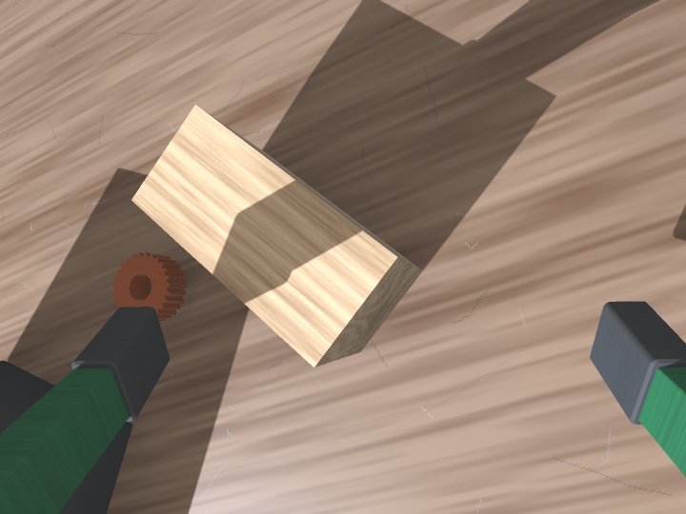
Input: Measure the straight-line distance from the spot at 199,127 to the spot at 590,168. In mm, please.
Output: 112
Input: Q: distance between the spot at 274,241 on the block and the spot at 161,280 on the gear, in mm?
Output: 68
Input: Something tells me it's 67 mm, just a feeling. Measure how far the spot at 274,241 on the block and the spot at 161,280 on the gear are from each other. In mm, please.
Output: 68
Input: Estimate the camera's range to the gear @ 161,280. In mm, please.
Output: 162
